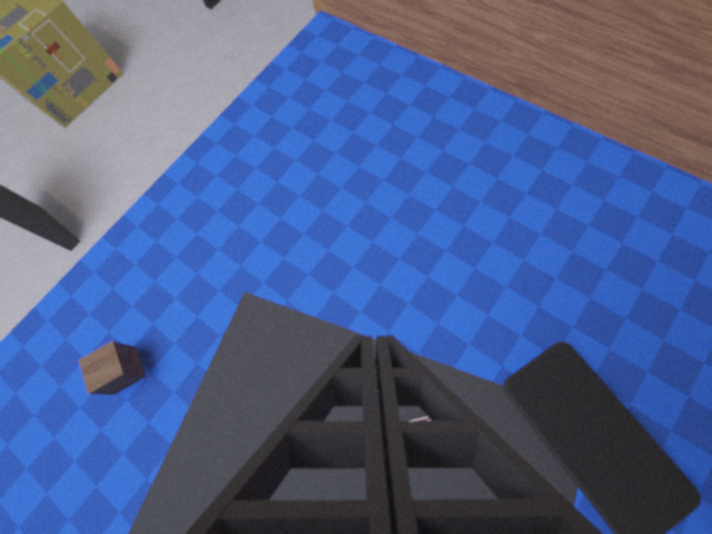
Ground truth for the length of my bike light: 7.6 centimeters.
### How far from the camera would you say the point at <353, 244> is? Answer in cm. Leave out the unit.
41.5

